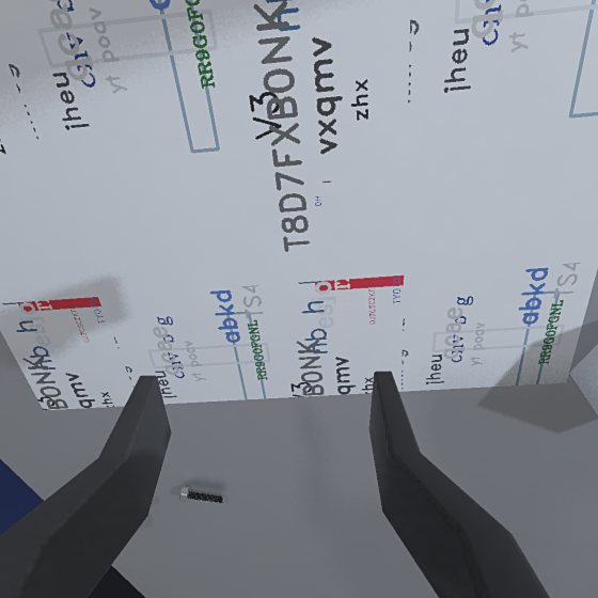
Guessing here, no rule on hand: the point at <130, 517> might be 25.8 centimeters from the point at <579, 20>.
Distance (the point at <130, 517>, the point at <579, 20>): 20.9 centimeters.
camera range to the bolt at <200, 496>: 31.4 centimeters.
